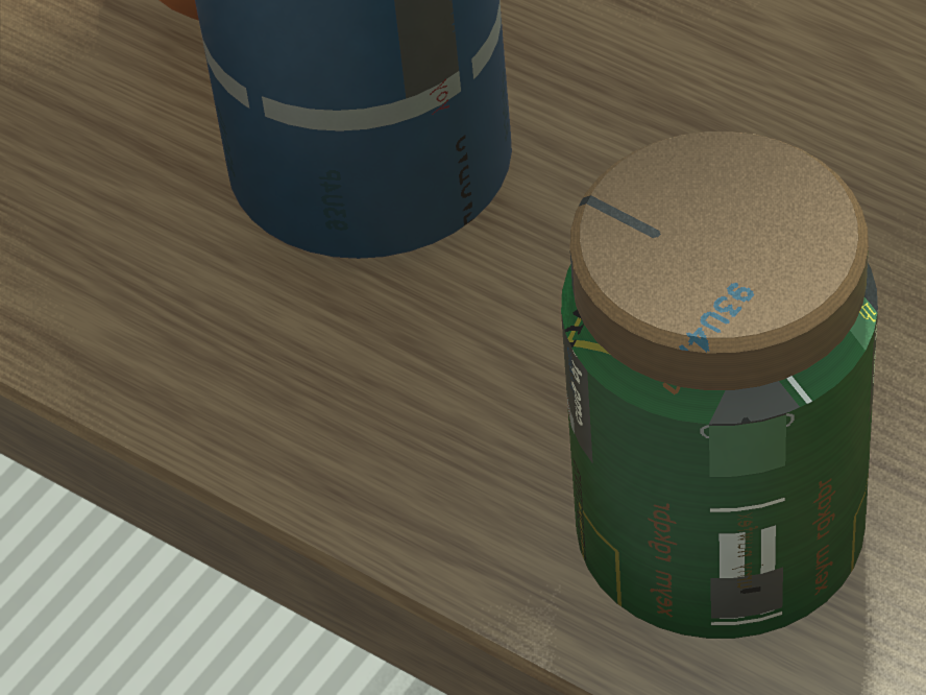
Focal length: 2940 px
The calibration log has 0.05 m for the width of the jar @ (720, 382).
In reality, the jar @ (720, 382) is 0.05 m wide.
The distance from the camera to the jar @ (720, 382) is 0.46 m.
